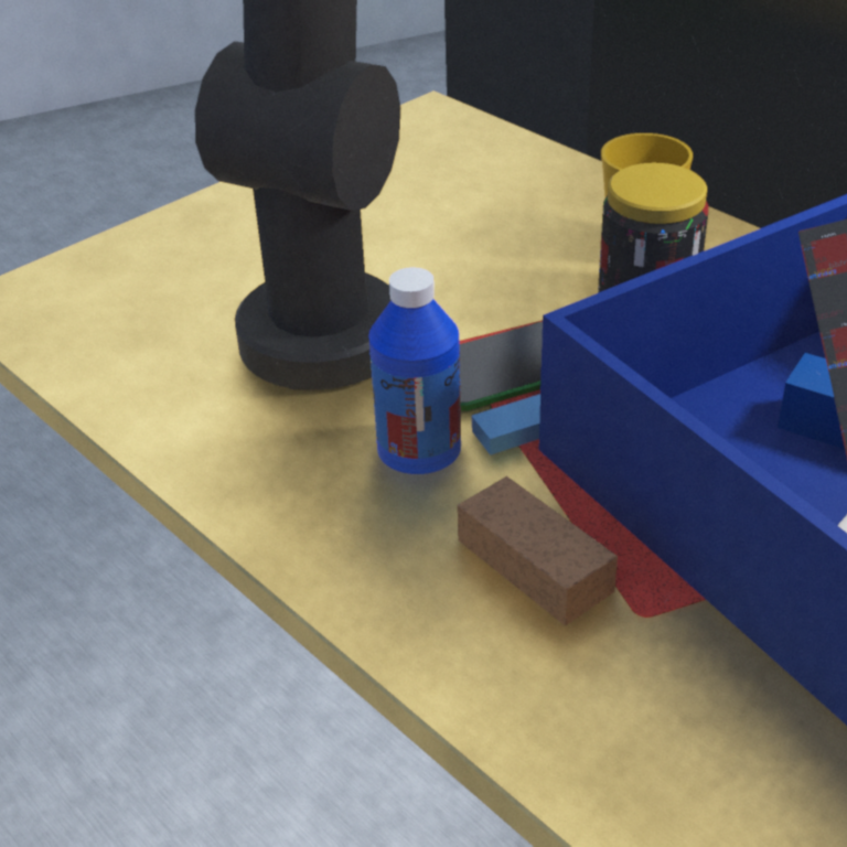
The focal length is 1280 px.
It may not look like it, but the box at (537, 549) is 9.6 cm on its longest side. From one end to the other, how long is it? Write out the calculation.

Real size ≈ 9.6 cm (your figure)
Answer: 9.6 cm
